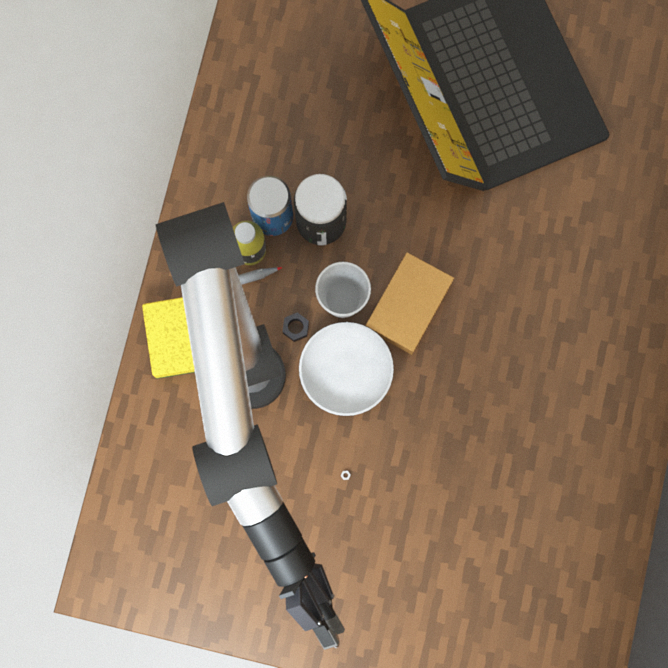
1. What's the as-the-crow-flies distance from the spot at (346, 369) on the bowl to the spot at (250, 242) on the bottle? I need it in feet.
0.8 feet
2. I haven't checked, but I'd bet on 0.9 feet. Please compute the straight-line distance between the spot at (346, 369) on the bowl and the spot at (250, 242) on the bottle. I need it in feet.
0.8 feet
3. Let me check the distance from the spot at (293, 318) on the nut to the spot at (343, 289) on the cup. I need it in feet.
0.3 feet
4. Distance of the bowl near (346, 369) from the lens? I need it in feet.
6.7 feet
